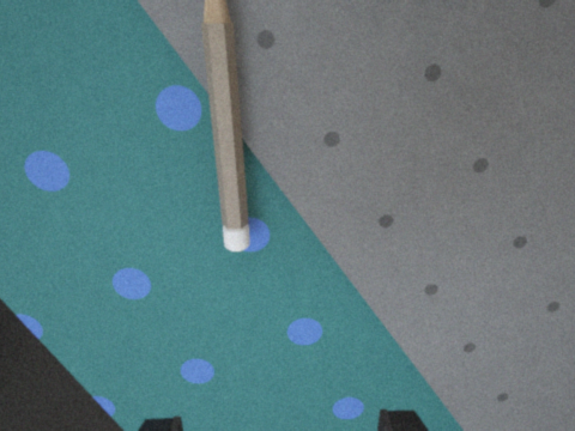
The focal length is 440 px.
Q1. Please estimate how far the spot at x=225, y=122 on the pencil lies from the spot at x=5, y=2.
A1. Approximately 7 centimeters.

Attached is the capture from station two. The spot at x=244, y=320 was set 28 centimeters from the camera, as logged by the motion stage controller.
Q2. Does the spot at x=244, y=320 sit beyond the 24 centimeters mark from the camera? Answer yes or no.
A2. Yes.

